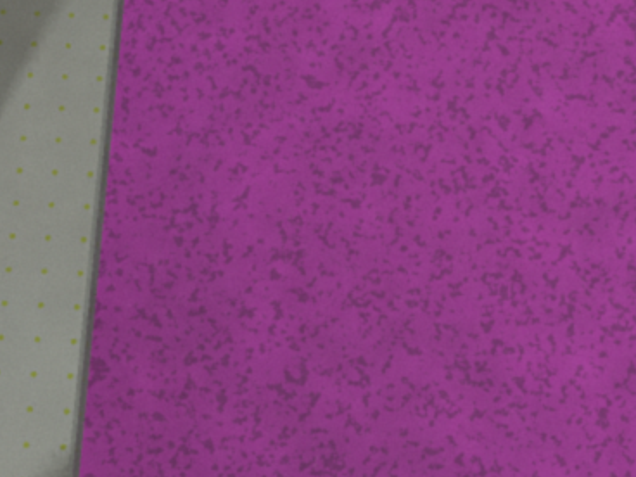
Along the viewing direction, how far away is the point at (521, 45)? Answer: 1.89 m.
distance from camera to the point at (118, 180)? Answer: 1.83 m.
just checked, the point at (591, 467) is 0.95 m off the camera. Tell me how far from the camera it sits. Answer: 0.95 m.
